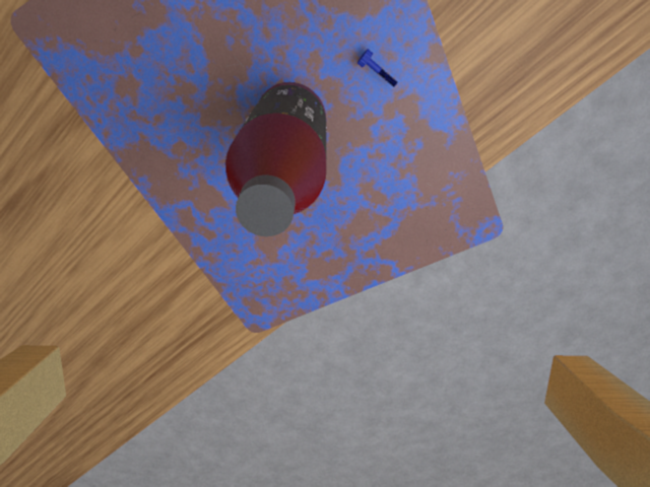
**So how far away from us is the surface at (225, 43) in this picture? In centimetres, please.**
35.5

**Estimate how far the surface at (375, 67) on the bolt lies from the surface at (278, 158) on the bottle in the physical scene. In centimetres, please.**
16.7

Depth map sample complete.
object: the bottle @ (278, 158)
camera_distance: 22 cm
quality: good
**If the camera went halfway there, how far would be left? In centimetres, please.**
11

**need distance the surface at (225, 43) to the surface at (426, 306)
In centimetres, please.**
117.4

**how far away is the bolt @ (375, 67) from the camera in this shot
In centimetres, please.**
32.7

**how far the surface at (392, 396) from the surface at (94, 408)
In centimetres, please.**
122.7

